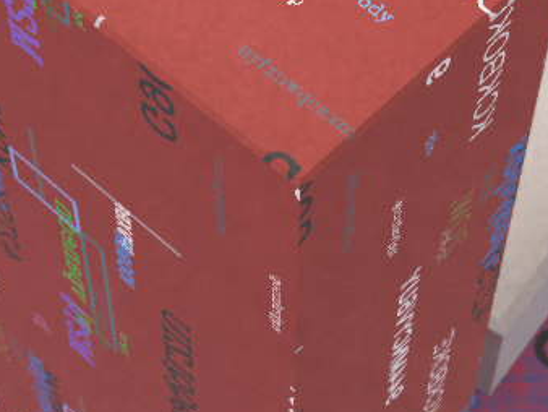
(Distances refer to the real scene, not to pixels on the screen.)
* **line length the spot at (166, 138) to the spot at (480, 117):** 4.8cm.
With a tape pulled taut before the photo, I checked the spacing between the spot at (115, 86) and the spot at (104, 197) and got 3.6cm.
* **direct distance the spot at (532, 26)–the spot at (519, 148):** 3.5cm.
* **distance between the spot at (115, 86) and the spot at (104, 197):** 3.6cm.
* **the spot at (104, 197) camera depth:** 29.4cm.
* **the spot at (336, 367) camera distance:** 29.8cm.
